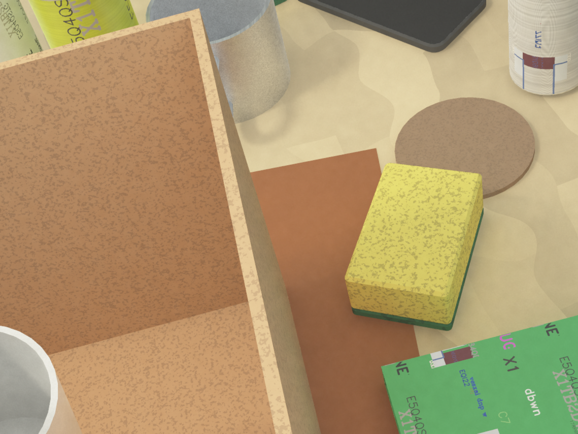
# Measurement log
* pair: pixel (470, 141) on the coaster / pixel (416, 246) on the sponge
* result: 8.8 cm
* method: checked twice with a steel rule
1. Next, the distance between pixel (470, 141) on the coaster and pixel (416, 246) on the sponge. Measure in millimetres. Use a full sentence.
Measured point to point, pixel (470, 141) on the coaster and pixel (416, 246) on the sponge are 88 millimeters apart.
